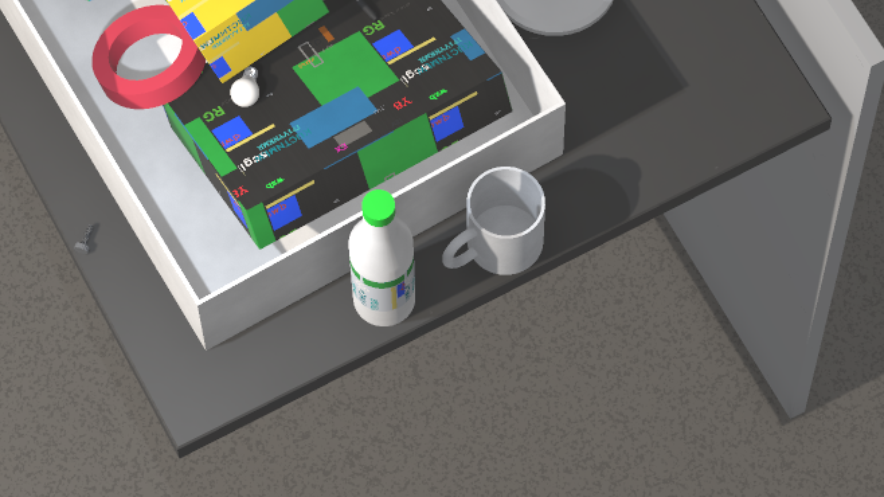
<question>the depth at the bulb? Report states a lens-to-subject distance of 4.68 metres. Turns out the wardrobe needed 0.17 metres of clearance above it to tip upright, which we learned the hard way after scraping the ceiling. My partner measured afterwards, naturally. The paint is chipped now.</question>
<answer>4.68 metres</answer>
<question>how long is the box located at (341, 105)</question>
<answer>0.38 metres</answer>
